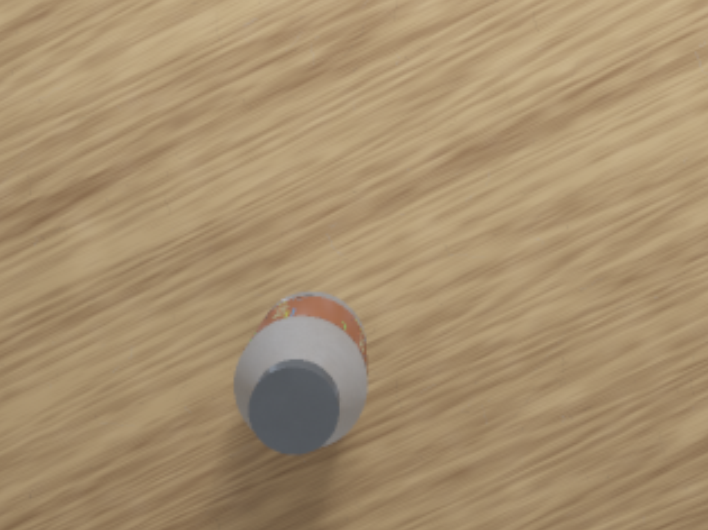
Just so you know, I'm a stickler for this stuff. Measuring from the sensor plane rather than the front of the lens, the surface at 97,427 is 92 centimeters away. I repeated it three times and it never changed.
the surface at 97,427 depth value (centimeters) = 92
